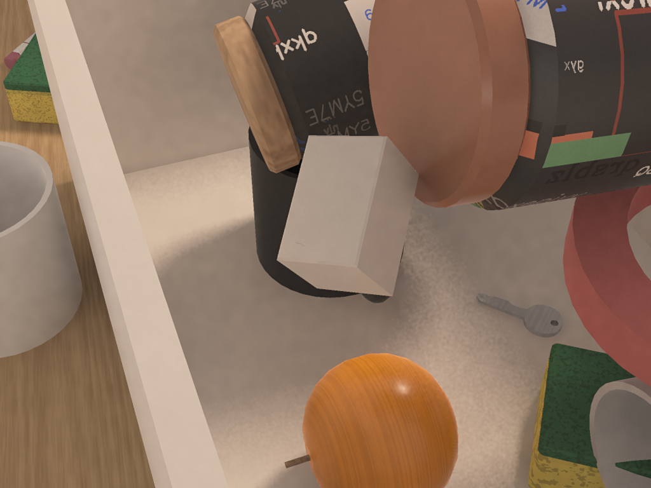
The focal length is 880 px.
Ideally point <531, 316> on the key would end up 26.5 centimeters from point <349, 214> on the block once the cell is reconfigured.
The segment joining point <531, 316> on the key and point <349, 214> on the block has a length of 23 centimeters.
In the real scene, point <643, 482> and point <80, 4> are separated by 35.1 centimeters, point to point.
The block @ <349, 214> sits 24.8 centimeters from the camera.
